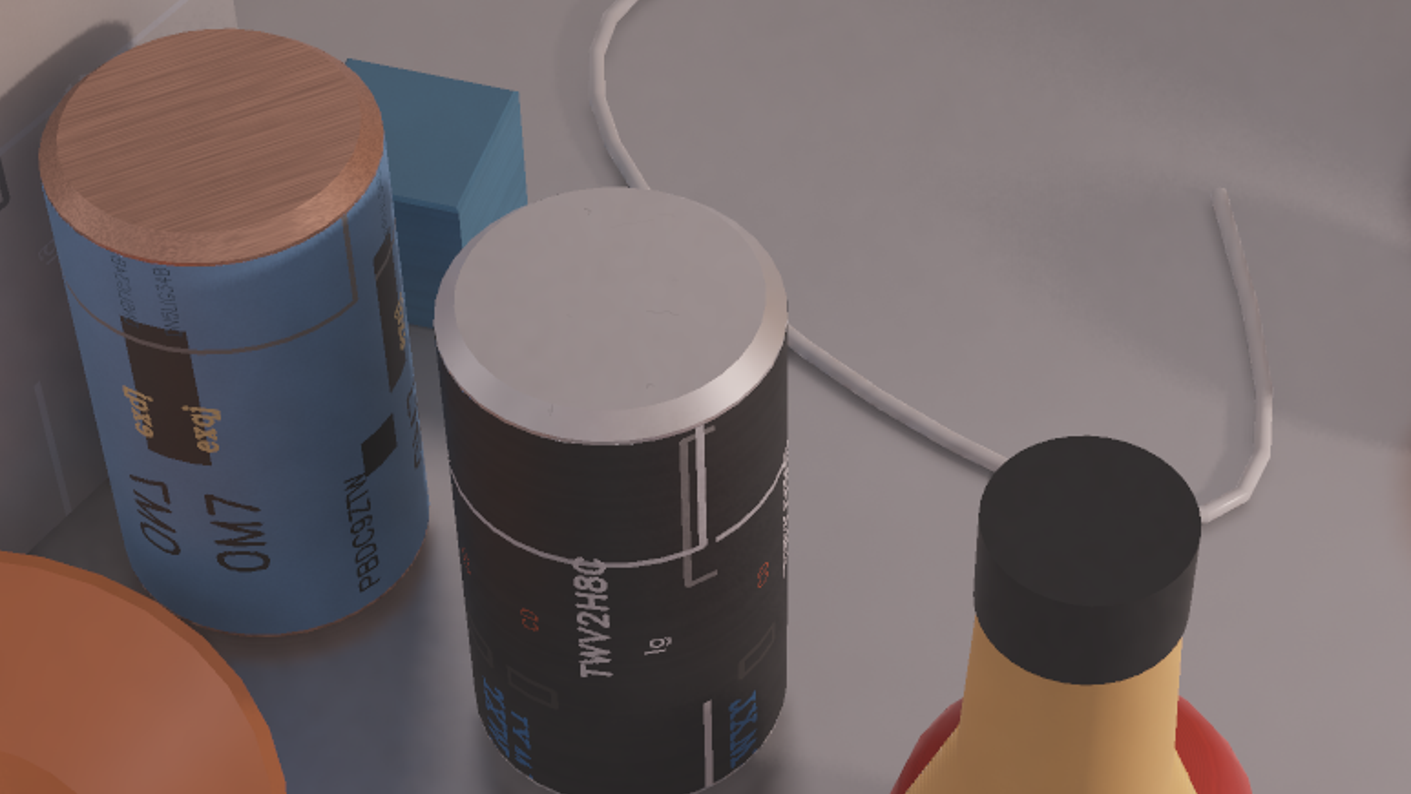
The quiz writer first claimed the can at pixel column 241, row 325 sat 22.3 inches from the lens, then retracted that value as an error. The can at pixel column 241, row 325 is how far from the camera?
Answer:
It's roughly 25.1 inches from the lens.
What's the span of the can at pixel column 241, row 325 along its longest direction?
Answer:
I'd say 5.2 inches.
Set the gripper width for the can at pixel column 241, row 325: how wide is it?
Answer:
I'd put it at 2.5 inches.
